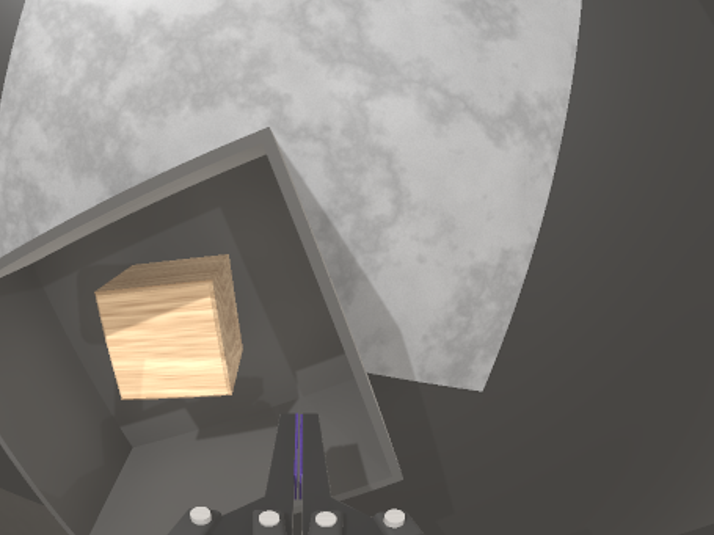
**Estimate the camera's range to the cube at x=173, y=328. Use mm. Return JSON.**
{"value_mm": 145}

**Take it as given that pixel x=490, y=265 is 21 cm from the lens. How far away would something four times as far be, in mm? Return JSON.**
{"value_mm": 840}

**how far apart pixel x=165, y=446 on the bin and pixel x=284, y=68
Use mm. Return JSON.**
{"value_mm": 194}

